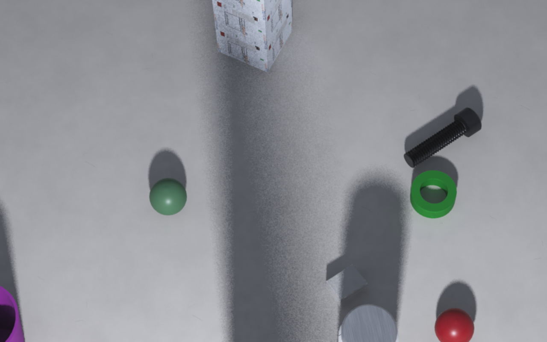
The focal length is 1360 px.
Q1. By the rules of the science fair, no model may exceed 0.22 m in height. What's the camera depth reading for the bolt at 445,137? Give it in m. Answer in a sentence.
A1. The distance from the camera to the bolt at 445,137 is 1.57 m.

